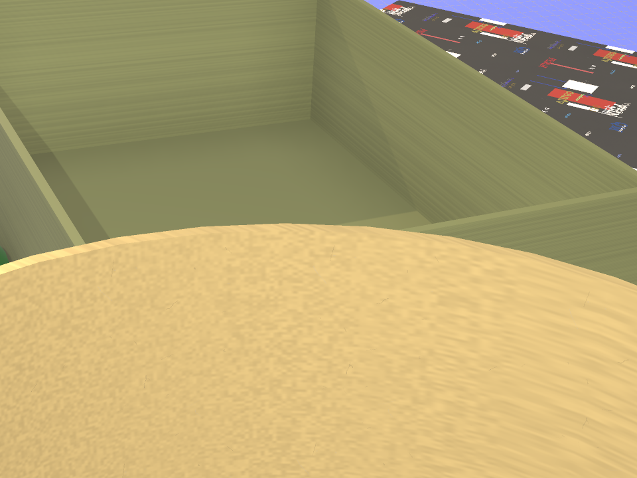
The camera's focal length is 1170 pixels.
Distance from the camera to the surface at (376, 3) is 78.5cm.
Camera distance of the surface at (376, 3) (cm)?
78.5 centimetres
